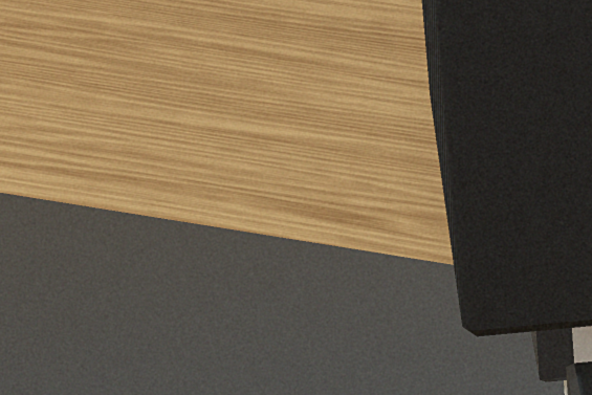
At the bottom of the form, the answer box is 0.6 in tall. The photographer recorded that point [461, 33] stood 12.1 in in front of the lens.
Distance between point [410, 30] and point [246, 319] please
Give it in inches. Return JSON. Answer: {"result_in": 68.3}
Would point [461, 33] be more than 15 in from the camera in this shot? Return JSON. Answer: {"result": false}
